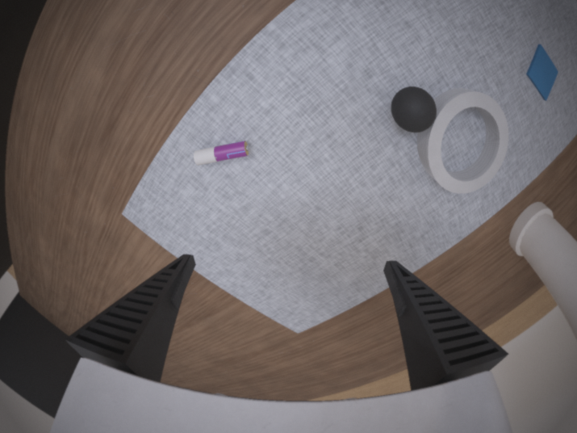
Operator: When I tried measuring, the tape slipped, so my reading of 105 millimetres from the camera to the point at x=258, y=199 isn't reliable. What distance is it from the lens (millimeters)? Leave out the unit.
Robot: 253
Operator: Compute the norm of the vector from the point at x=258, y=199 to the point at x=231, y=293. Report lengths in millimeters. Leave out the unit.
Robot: 161
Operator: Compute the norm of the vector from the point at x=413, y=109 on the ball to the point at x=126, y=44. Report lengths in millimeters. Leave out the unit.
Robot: 264
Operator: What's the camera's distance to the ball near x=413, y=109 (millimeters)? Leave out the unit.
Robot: 161
